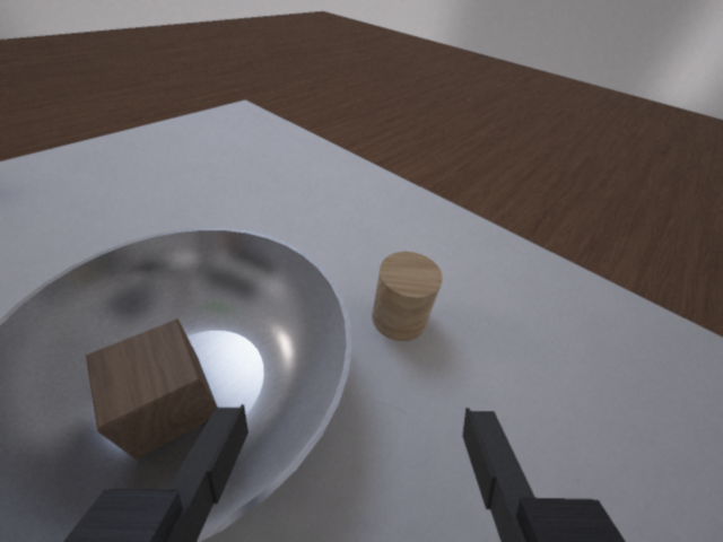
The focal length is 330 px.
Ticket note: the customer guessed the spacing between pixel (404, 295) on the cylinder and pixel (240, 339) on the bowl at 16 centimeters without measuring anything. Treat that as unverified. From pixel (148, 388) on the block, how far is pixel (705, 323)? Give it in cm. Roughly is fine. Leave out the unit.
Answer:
179
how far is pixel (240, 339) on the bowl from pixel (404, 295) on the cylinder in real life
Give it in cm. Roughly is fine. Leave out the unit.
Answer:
12
